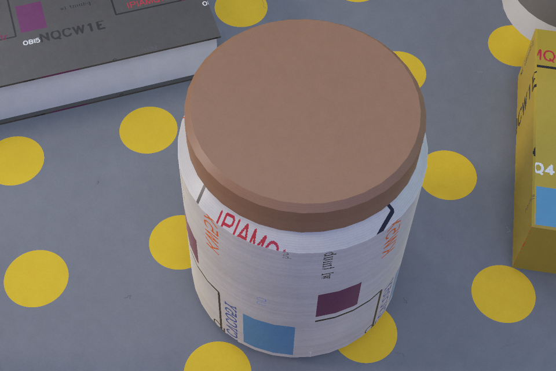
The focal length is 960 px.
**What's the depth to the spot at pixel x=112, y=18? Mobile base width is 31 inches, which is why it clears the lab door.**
approximately 16.5 inches

